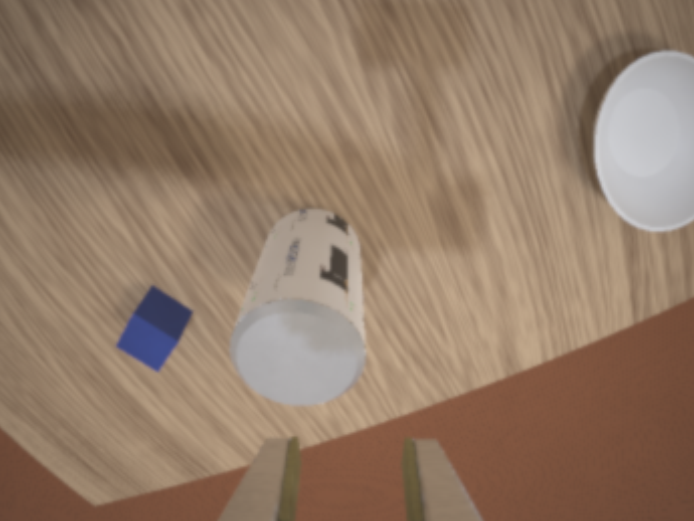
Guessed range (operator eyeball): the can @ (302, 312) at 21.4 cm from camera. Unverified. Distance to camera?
18.8 cm.
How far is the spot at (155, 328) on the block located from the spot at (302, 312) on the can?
15.9 cm.
